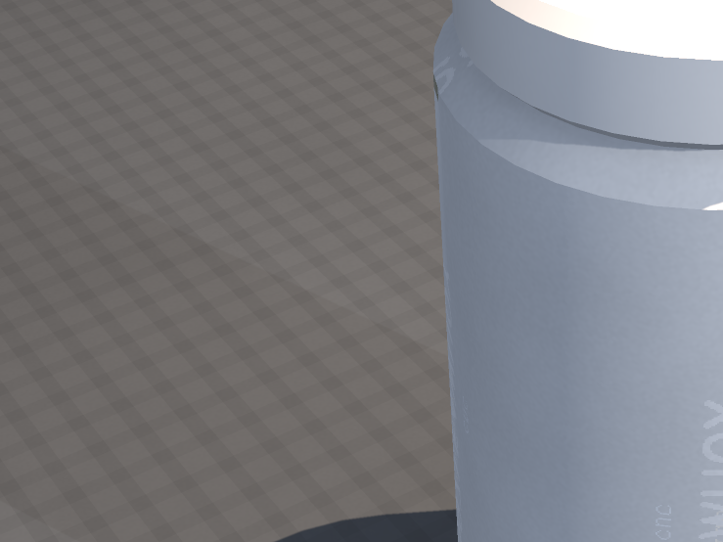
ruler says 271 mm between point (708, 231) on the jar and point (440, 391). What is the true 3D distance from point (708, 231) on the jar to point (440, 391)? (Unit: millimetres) 271 mm
